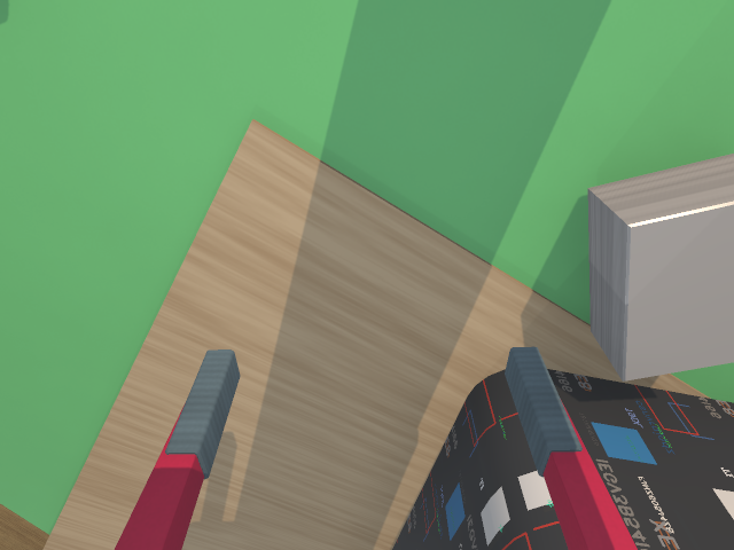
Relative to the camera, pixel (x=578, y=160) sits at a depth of 0.146m.
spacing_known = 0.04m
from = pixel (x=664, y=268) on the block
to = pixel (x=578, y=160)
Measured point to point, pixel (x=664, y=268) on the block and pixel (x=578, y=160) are 0.04m apart.
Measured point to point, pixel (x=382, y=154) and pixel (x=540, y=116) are 0.047m apart.
